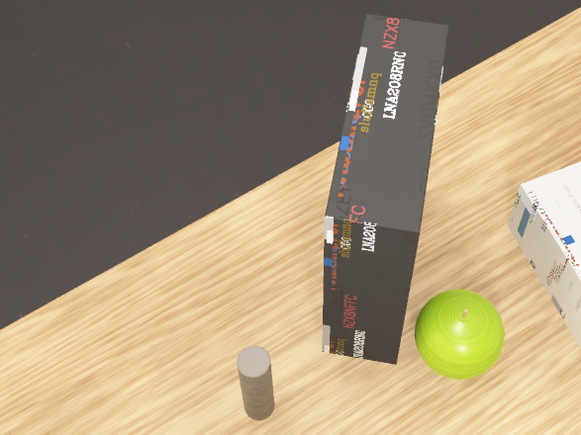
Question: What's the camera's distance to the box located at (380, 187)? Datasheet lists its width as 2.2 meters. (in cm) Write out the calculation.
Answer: 2.2 meters can't be right, so I'll go by the picture.
Actual size ≈ 5.8 cm
Endpoints: (331, 182), (424, 195)
Size in the image = √((424 - 331)² + (195 - 182)²) = 94 px
Focal length ≈ 1010 px
Depth = focal length × actual size / size in the image = 1010 × 5.8 / 94 = 62.3 cm
